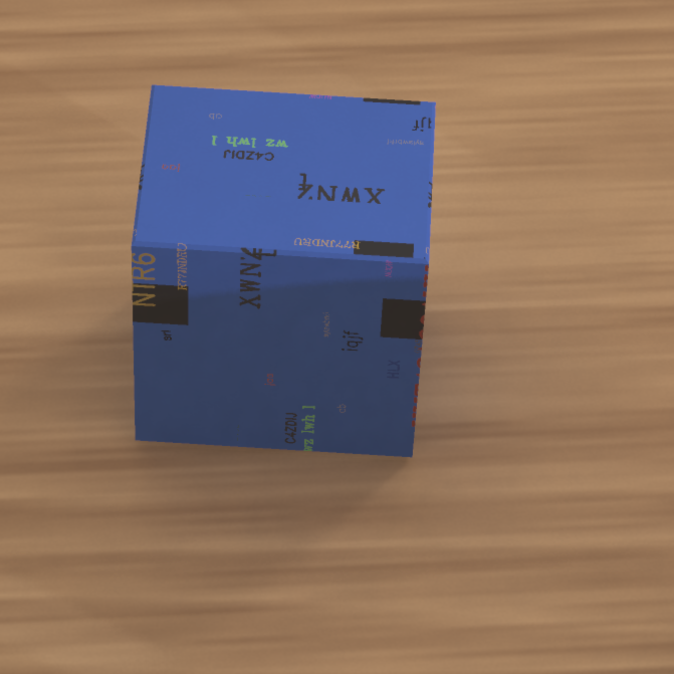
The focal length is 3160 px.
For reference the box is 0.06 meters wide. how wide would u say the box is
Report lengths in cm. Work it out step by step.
Physical size = 6.0 cm (from the question)
Answer: 6.0 cm
